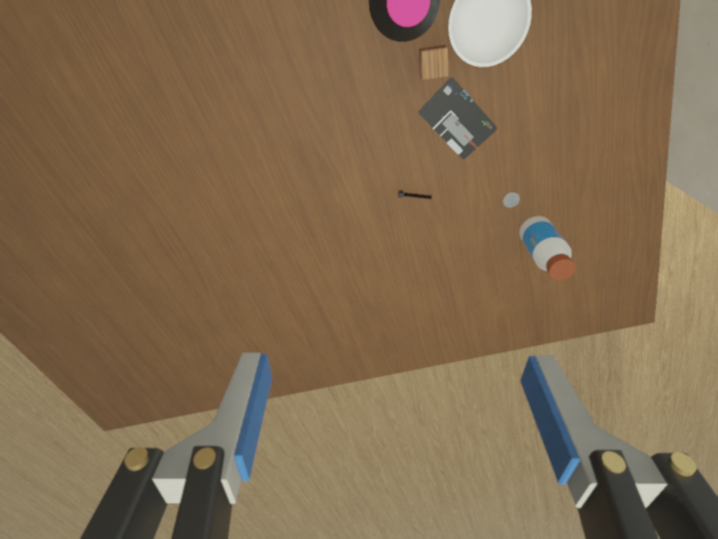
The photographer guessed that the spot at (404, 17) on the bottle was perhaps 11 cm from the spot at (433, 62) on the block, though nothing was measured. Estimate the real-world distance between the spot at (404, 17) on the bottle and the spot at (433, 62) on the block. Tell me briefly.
15.5 cm or so.
